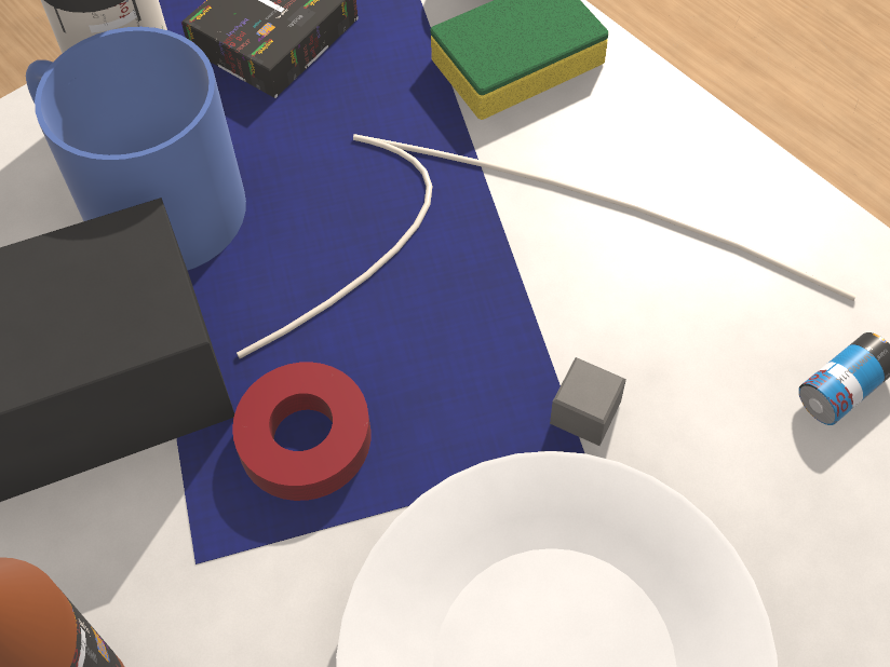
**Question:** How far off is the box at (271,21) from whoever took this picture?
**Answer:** 75.7 centimeters

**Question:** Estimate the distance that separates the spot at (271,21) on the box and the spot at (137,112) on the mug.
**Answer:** 11.1 centimeters

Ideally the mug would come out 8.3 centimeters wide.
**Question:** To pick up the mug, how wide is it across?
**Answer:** 8.8 centimeters

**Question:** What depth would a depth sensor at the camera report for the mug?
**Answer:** 69.2 centimeters

